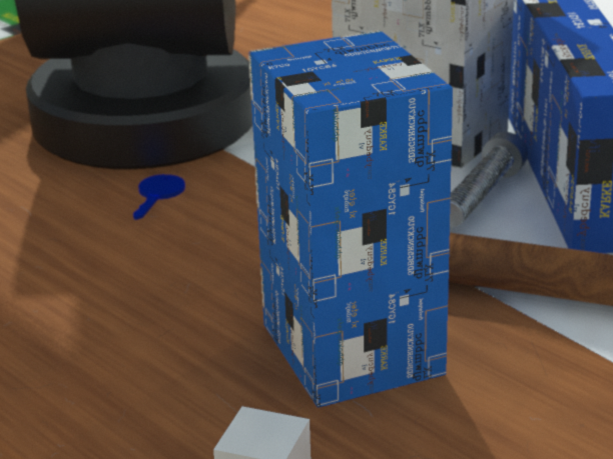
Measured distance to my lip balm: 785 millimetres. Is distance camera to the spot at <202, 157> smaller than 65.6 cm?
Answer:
no
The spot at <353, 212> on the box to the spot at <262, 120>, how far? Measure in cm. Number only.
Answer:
6.3
